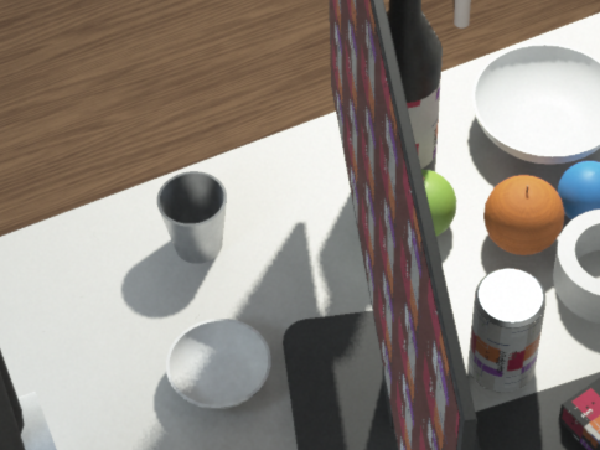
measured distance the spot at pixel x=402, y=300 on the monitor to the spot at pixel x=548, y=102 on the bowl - 64 centimeters
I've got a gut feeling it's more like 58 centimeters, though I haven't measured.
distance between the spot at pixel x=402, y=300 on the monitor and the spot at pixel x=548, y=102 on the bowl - 64 centimeters
